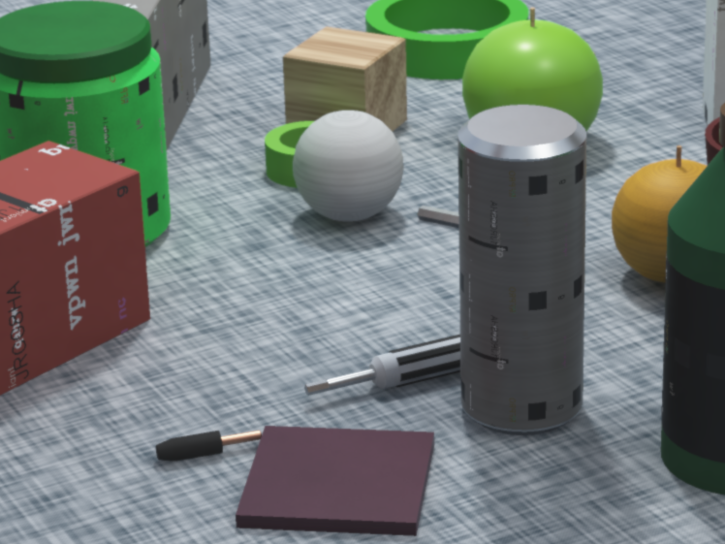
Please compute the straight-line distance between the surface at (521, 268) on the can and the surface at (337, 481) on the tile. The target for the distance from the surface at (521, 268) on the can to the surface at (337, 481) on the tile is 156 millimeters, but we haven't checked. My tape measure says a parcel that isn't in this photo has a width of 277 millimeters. approx. 116 millimeters
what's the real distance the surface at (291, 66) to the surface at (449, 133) approx. 97 millimeters
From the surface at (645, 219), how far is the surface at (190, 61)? approx. 356 millimeters
